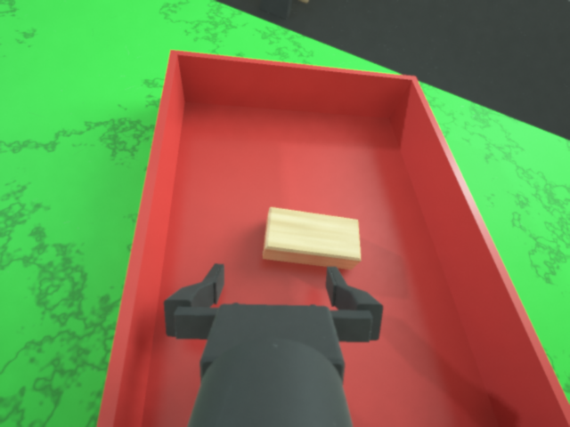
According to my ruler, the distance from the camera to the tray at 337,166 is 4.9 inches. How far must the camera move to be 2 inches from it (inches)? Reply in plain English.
That would be 2.9 inches.
